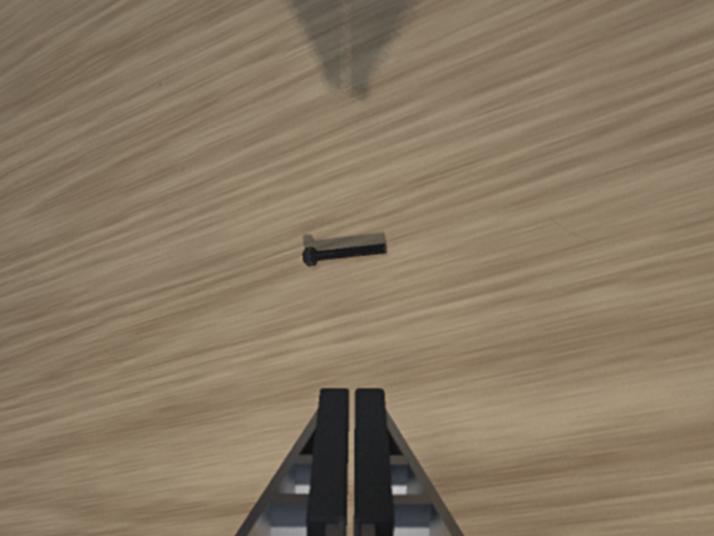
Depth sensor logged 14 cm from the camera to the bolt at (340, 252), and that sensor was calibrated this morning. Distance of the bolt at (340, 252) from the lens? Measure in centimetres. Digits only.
14

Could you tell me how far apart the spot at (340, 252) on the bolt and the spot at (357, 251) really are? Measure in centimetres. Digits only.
0.5

